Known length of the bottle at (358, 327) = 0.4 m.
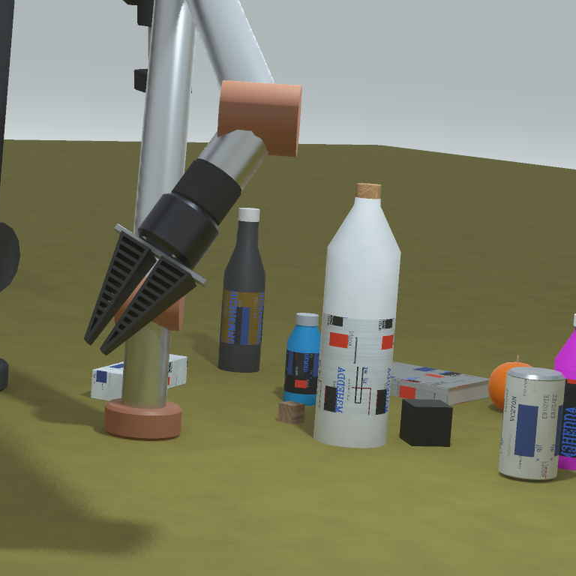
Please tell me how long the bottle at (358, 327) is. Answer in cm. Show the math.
True span ≈ 40.0 cm (given)
No estimate is needed, so the answer is 40.0 cm.
